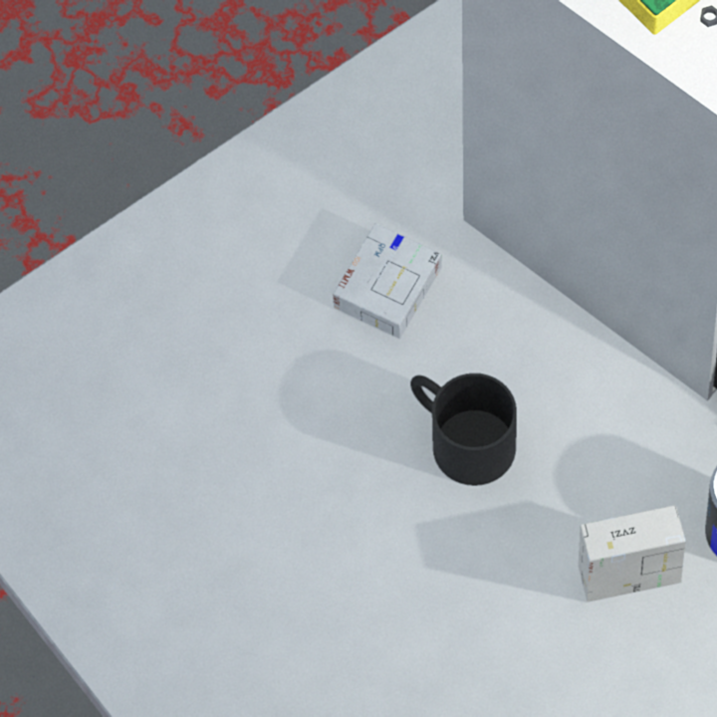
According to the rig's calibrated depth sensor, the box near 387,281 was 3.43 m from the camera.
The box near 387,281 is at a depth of 3.43 m.
